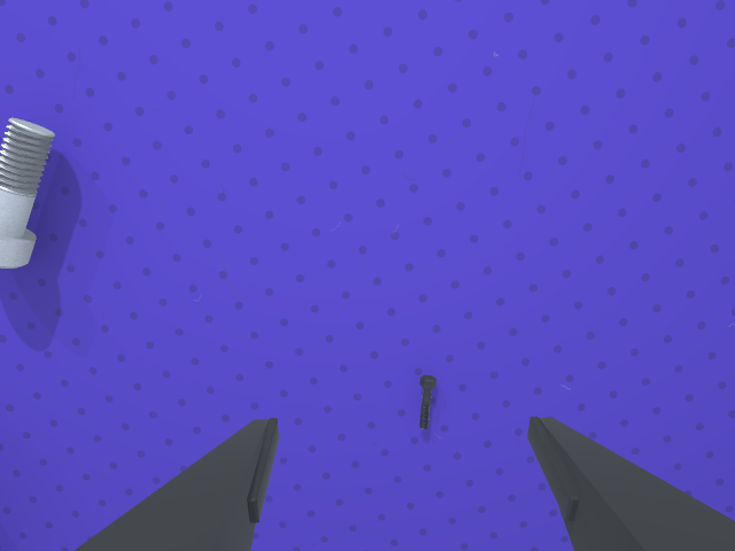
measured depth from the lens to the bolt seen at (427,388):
16.2 cm
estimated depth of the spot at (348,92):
14.9 cm
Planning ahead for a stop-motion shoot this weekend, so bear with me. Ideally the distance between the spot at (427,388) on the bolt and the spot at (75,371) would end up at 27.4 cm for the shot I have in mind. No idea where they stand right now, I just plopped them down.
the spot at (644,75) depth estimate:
14.6 cm
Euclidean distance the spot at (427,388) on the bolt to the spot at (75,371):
12 cm
